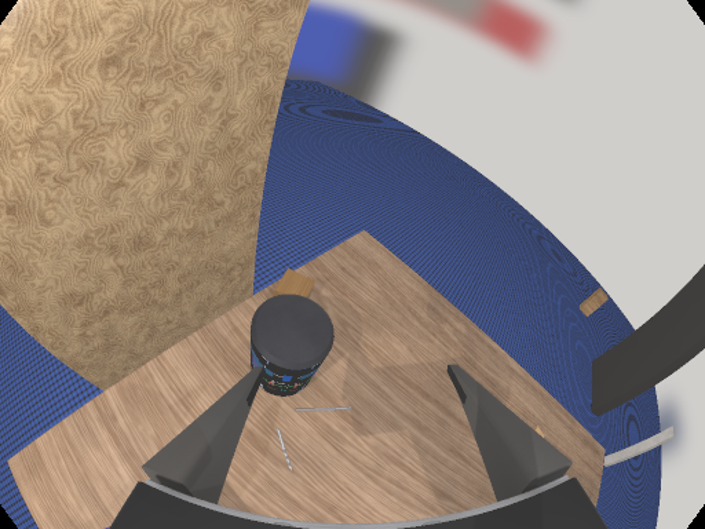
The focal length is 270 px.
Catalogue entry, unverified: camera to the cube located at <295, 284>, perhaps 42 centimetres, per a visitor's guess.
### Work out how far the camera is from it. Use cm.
33.3 centimetres

